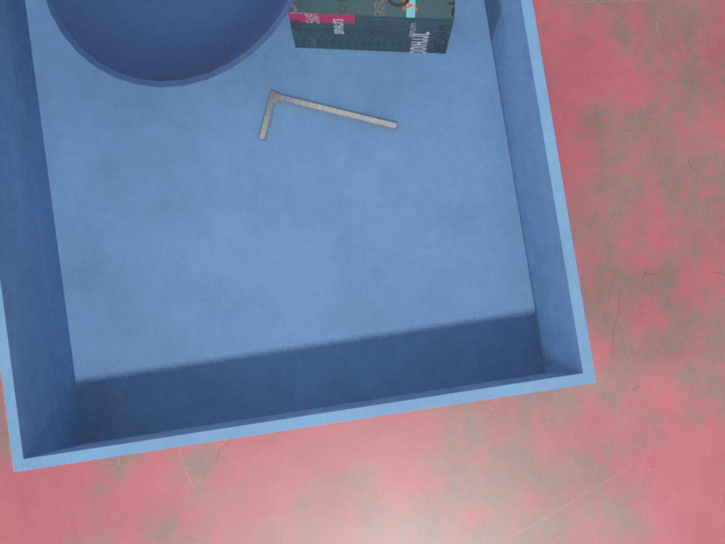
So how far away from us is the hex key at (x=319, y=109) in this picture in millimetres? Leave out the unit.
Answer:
671
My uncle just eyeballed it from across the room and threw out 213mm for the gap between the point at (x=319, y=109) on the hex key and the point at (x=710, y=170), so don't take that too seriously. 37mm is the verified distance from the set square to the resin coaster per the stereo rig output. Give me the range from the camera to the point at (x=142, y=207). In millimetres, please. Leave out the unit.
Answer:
672
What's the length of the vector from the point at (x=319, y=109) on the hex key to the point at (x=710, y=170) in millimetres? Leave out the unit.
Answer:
216
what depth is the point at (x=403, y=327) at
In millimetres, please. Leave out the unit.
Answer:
666
